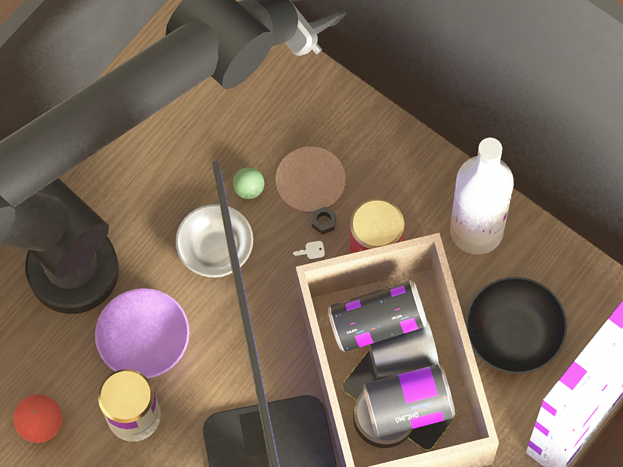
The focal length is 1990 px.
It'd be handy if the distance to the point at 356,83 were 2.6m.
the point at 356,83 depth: 2.9m
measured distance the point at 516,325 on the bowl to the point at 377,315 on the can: 0.23m
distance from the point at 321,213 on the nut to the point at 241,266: 0.14m
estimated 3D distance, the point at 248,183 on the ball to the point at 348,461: 0.45m
